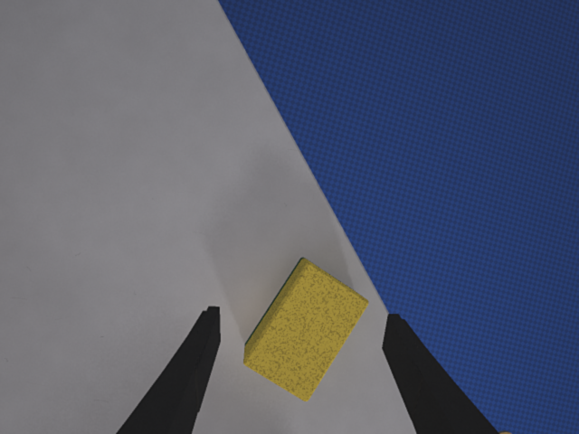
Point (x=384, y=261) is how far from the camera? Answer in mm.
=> I'd estimate 1089 millimetres.
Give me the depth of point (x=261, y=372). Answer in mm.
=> 226 millimetres.
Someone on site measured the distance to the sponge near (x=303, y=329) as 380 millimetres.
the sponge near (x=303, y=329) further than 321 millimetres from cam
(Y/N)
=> Y
